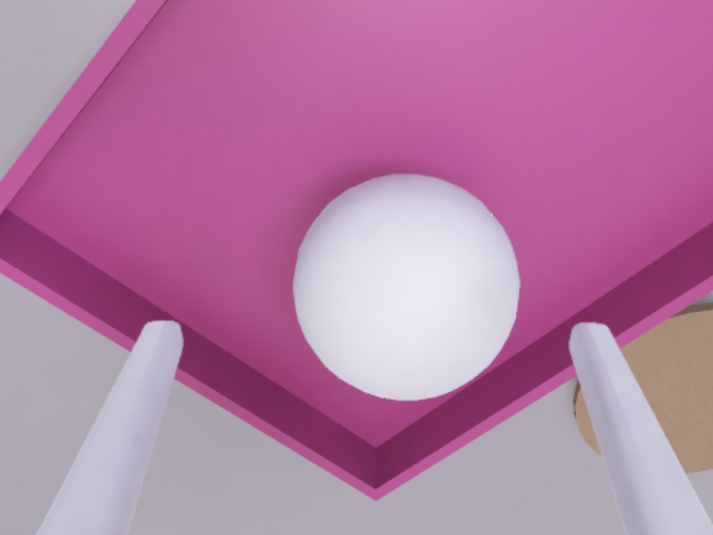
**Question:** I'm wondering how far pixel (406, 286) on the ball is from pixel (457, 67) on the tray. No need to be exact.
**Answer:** The 3D distance between pixel (457, 67) on the tray and pixel (406, 286) on the ball comes to 7 cm.

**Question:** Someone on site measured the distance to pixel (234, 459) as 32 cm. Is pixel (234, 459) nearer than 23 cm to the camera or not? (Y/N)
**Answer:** N

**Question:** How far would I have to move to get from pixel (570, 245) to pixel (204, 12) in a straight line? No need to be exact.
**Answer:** A straight line from pixel (570, 245) to pixel (204, 12) would be 14 cm long.

